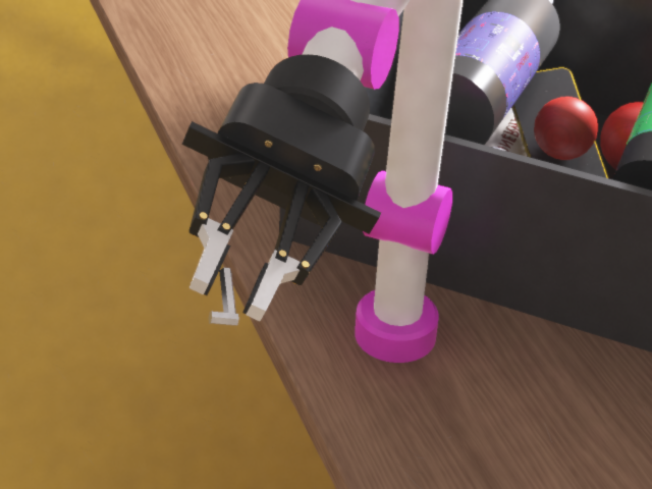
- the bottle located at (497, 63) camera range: 1244 millimetres
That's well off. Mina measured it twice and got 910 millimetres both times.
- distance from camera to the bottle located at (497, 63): 910 millimetres
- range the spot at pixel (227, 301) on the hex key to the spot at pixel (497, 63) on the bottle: 433 millimetres
